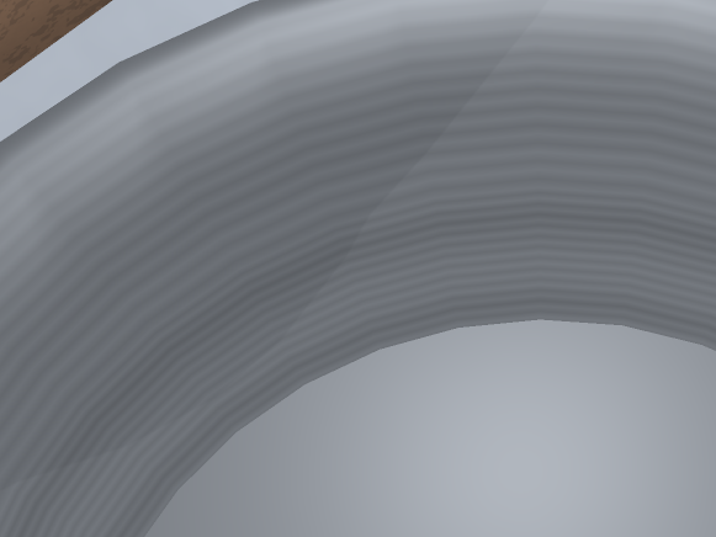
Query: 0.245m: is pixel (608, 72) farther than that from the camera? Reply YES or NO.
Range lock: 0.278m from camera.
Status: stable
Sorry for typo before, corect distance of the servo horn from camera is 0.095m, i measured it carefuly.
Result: YES
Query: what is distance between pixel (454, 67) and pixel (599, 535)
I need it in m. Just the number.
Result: 0.05
